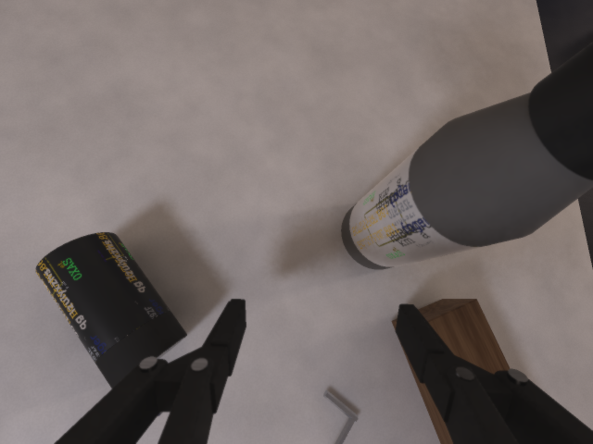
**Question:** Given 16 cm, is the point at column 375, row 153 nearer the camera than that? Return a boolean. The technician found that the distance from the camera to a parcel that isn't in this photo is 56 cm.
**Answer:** False

